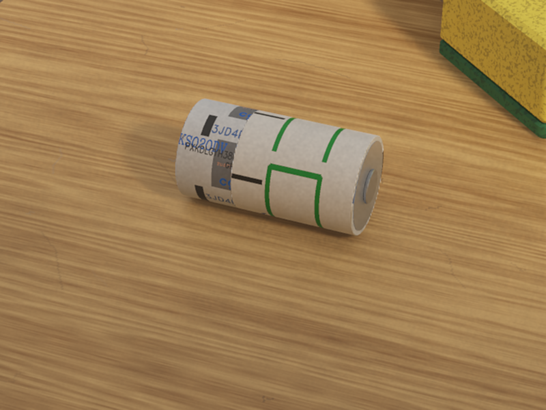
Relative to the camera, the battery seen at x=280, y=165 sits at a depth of 474 millimetres.
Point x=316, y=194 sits 471 millimetres from the camera.
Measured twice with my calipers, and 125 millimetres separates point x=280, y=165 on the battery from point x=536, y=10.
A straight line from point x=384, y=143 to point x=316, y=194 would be 69 millimetres long.
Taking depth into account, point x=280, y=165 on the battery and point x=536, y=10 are 125 millimetres apart.
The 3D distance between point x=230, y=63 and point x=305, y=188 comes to 121 millimetres.
